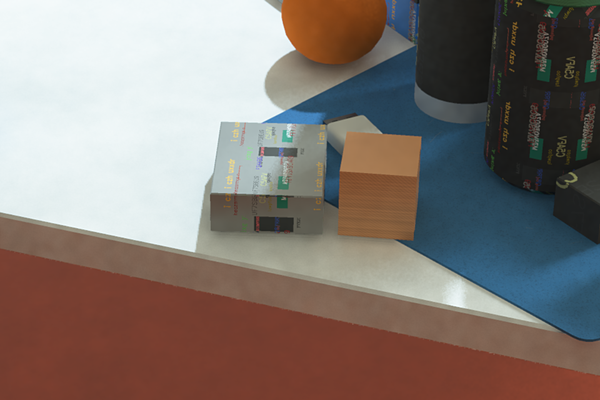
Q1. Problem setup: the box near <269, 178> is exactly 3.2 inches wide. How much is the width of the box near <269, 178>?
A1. 3.2 inches

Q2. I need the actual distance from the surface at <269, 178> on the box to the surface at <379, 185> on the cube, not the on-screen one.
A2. approximately 3.3 inches

